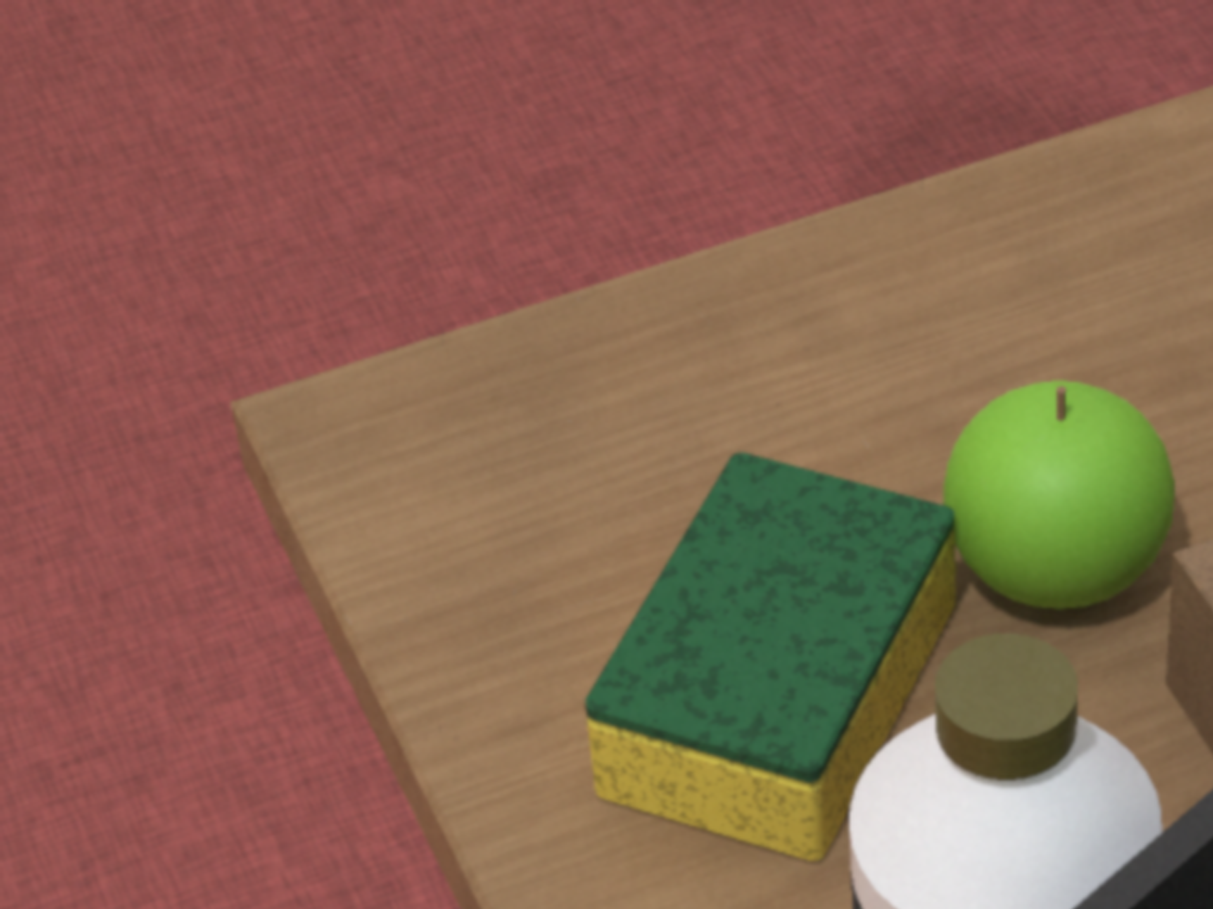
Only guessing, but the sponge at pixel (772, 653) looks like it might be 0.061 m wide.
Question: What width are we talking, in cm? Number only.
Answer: 7

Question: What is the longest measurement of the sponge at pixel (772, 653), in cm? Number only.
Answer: 10.4

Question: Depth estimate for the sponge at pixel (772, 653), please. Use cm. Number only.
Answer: 90.6

